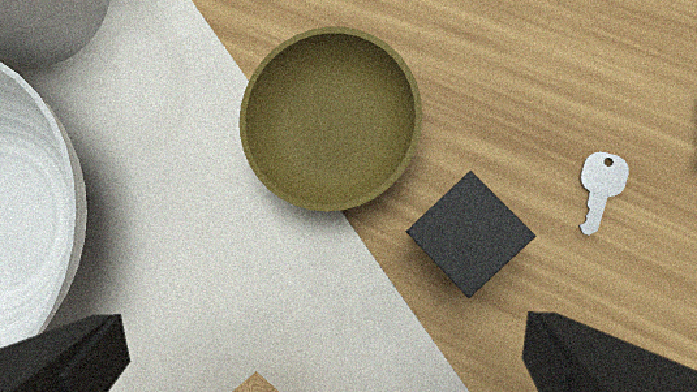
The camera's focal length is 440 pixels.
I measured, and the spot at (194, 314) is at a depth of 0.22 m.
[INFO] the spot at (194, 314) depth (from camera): 0.22 m
